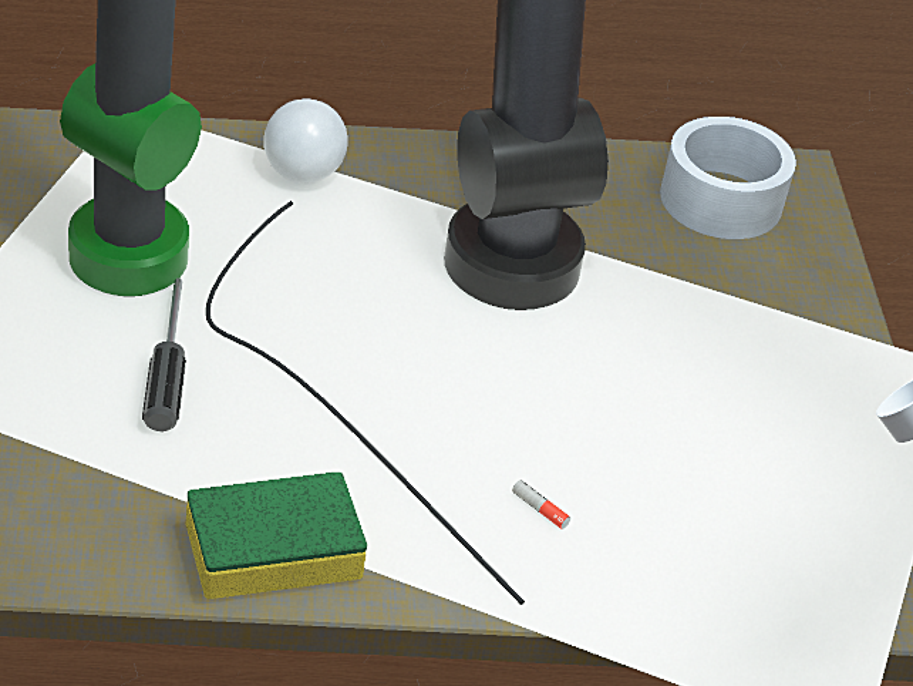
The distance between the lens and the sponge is 1.29 m.
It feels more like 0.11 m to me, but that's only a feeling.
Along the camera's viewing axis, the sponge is 1.29 m out.
